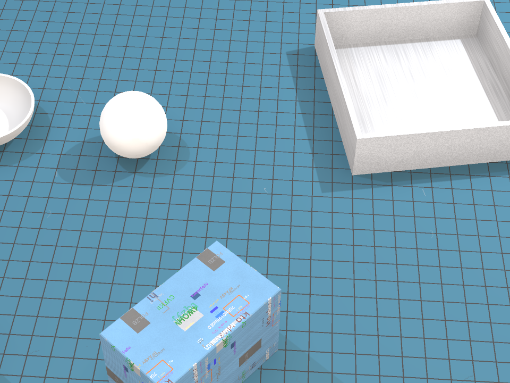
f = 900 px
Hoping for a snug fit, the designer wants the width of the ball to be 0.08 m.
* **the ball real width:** 0.07 m.
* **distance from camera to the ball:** 0.87 m.
